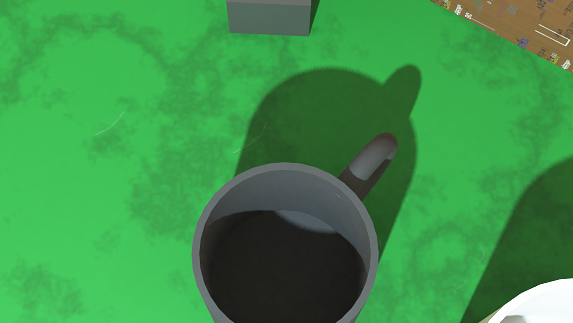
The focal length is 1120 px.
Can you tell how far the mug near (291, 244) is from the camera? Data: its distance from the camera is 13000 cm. About 50.9 cm, going by the photo. Is 13000 cm a typo?
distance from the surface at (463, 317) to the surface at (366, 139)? 9.3 cm
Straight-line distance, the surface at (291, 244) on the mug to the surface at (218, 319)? 9.1 cm
